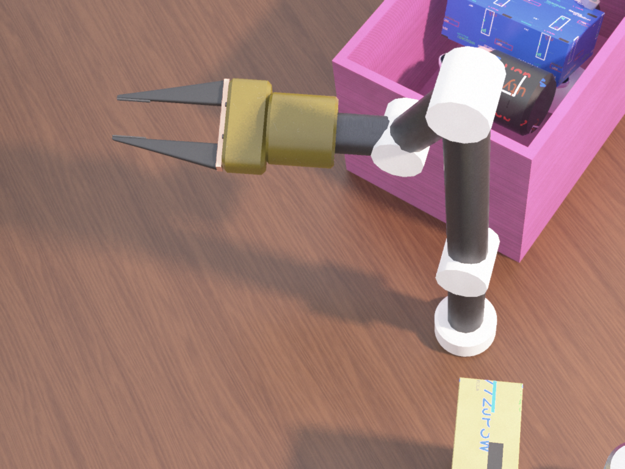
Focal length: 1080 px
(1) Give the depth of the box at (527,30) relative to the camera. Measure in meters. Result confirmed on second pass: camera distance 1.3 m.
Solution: 1.3 m
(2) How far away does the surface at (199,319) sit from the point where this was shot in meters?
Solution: Roughly 1.35 m
